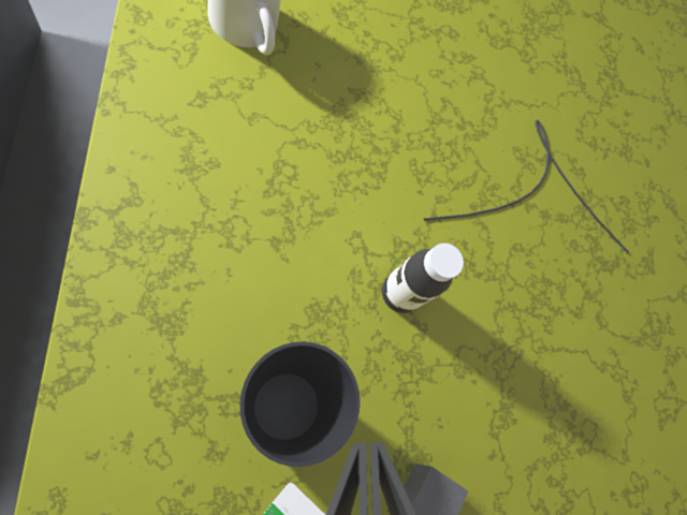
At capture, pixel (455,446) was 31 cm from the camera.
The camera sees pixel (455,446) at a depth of 31 cm.
